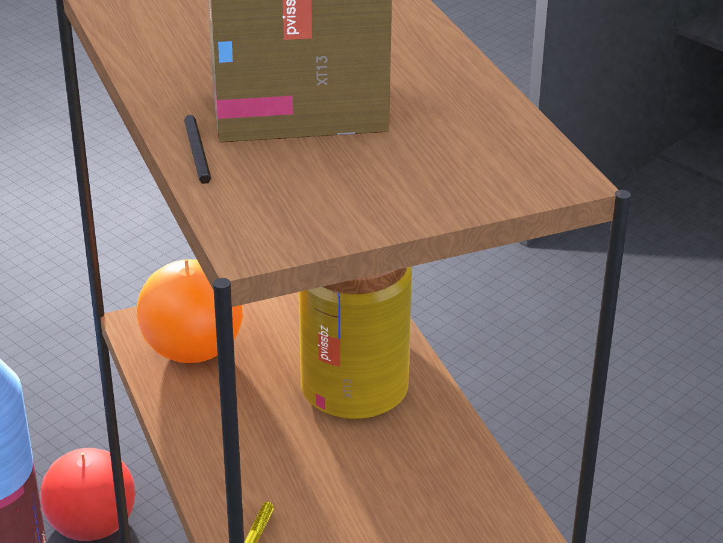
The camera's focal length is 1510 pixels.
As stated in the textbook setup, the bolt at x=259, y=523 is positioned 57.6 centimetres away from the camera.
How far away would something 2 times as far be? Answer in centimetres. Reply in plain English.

Going by the figure you gave, it's 115.2 centimetres.

